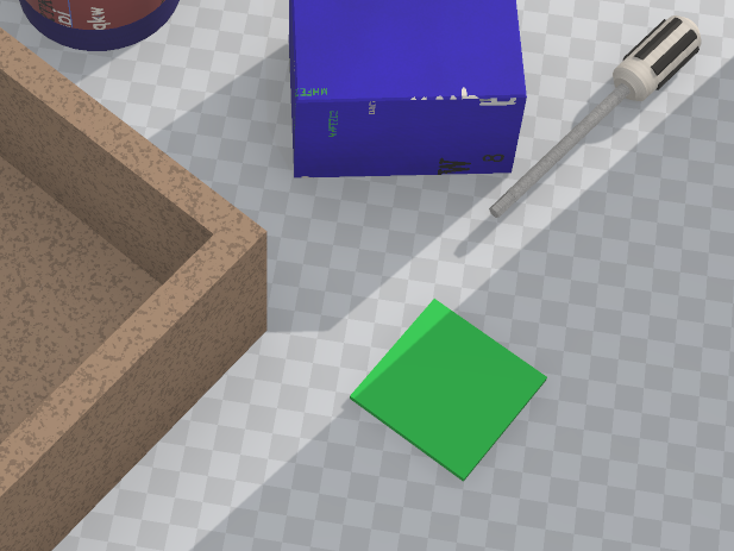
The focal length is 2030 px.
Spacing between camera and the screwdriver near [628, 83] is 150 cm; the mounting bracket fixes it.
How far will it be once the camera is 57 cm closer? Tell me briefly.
That comes to 93 cm.
